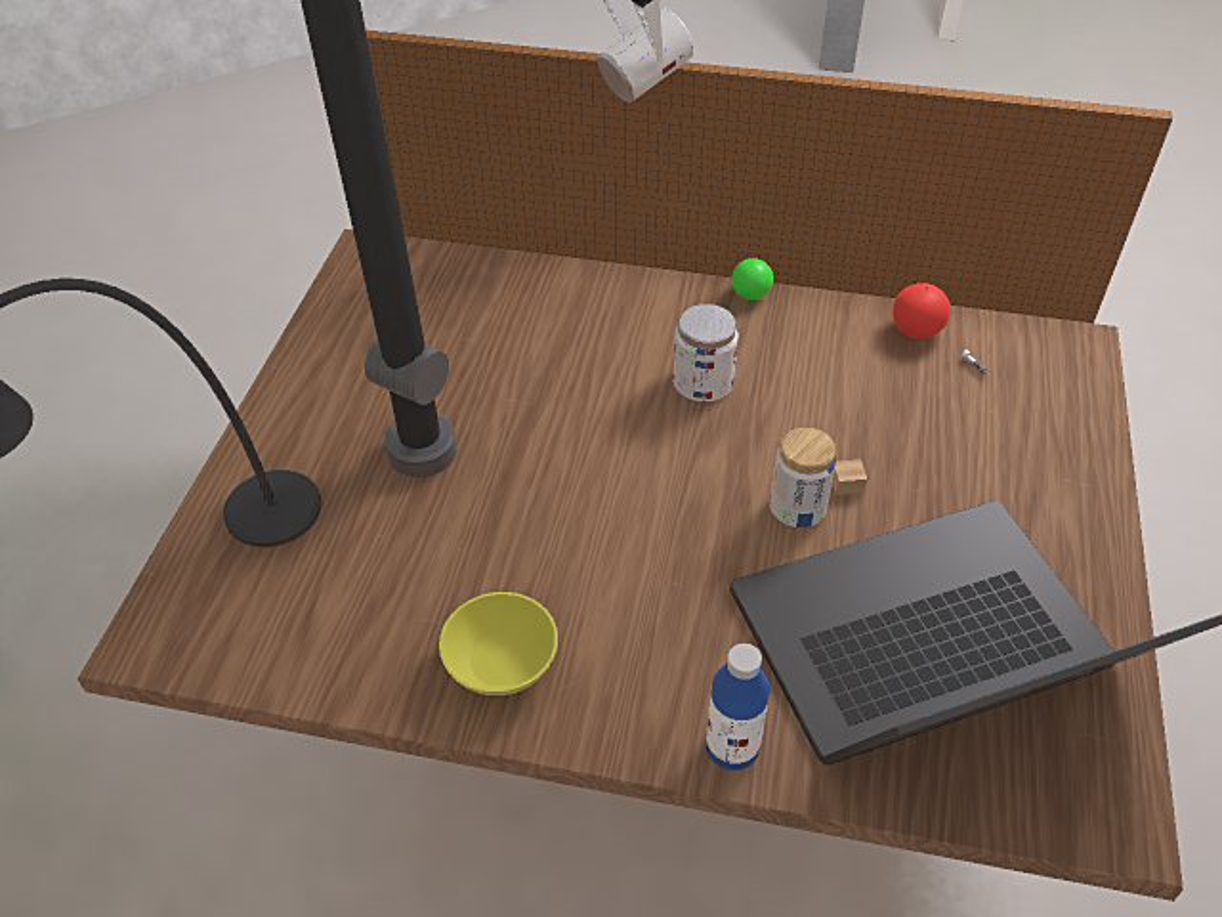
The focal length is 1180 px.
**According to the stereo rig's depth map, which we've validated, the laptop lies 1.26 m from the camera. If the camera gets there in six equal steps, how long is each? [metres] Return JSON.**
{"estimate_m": 0.21}

